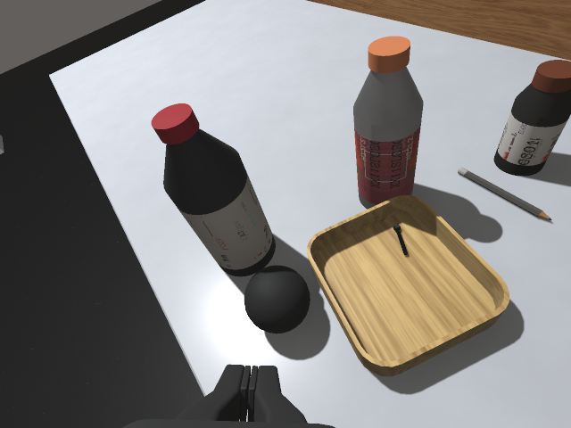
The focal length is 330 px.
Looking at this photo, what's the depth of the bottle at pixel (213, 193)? 24.5 cm.
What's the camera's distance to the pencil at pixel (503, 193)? 32.4 cm.
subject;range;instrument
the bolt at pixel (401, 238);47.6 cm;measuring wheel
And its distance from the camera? 47.6 cm.
